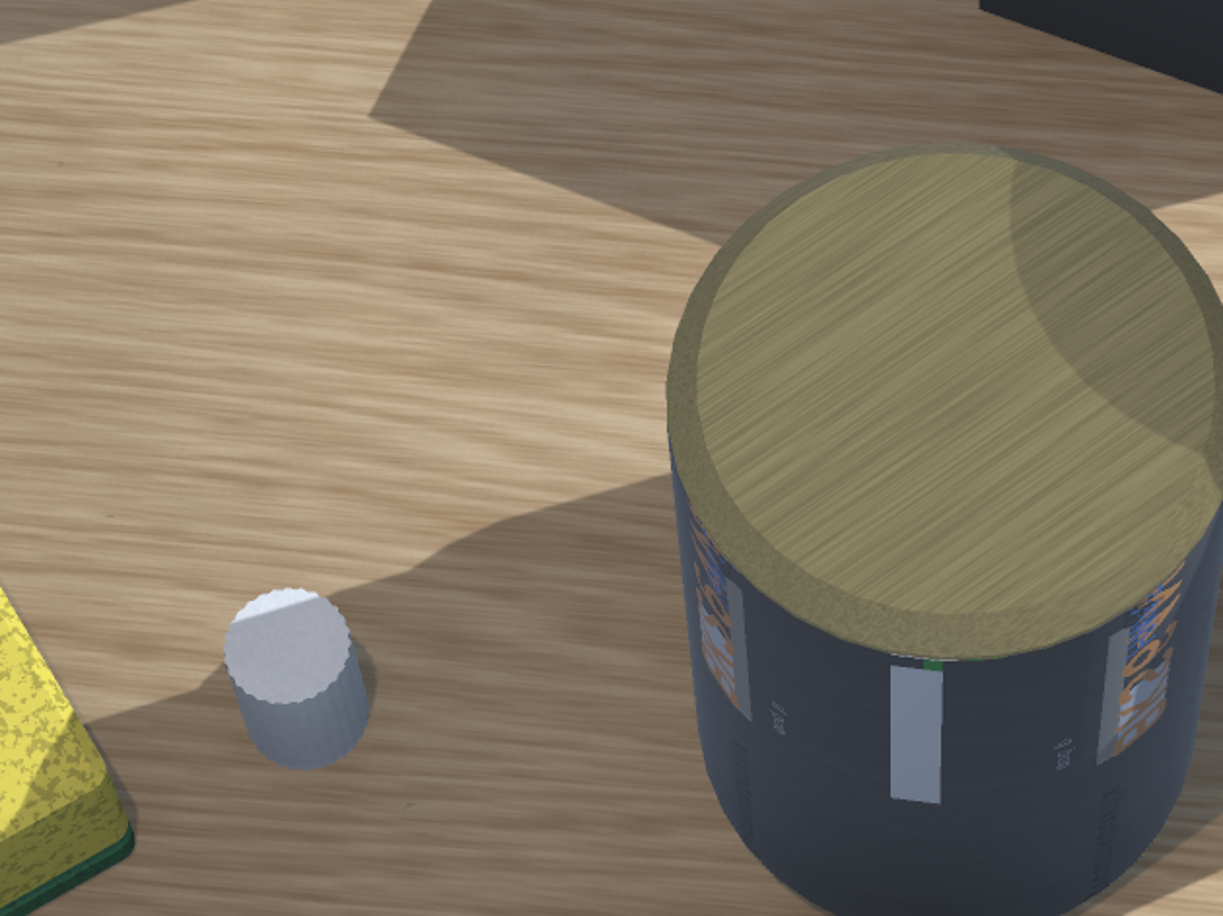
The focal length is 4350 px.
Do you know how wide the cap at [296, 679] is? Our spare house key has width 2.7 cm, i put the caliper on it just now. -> Maybe 1.8 cm.
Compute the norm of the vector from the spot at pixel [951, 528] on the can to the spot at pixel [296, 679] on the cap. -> Roughly 12.7 cm.
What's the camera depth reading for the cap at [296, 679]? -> Roughly 62.5 cm.
